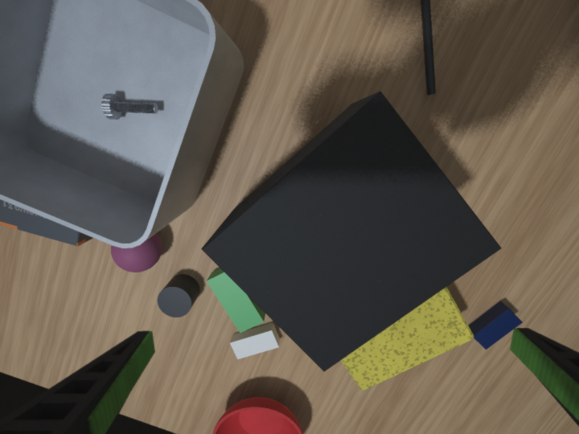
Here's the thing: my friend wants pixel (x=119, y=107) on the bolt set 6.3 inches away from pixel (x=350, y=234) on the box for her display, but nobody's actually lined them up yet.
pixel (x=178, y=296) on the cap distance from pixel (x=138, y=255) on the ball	2 inches
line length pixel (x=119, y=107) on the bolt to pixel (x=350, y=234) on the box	8 inches
